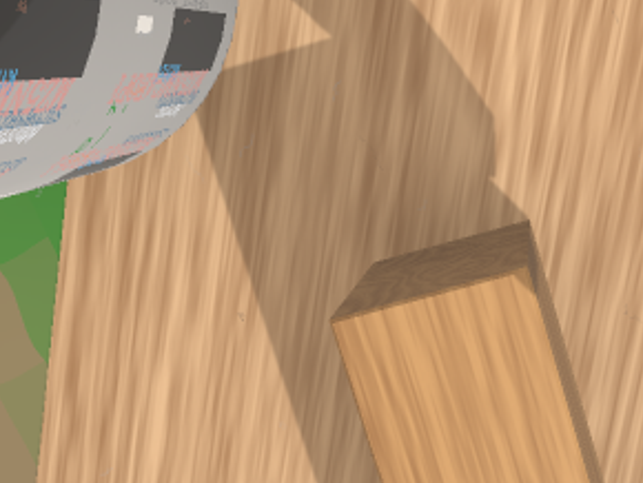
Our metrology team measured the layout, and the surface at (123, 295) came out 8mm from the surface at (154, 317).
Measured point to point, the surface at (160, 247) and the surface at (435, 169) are 60mm apart.
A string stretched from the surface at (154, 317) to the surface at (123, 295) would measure 8mm.
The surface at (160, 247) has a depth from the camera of 223mm.
